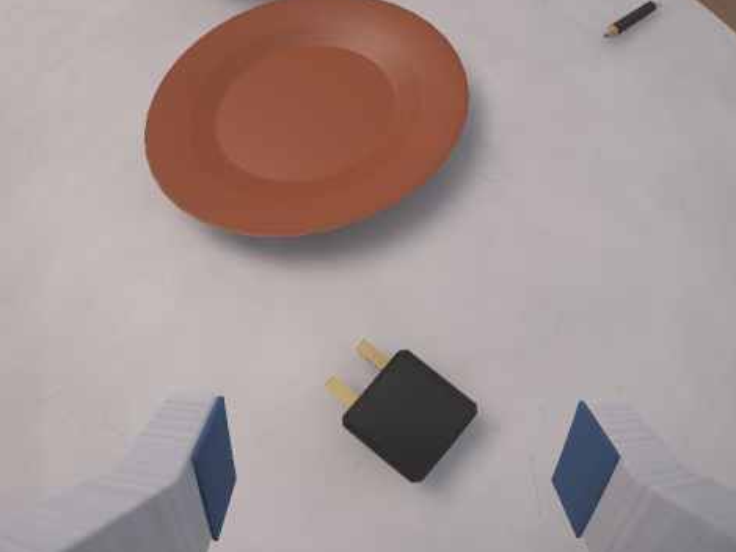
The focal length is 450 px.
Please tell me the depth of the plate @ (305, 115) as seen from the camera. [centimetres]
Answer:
26.7 cm
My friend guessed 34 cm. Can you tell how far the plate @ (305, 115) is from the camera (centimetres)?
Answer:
26.7 cm
